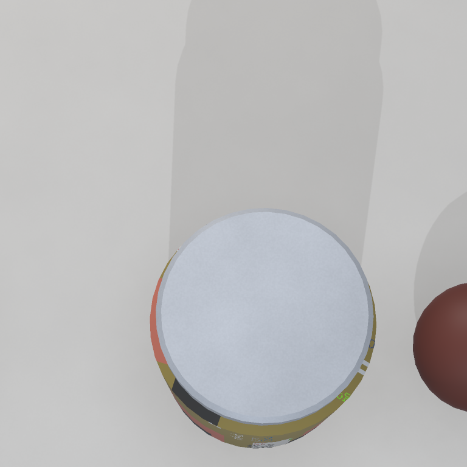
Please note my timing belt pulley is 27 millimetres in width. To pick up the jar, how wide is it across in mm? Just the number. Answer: 83
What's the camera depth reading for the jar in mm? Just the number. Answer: 391
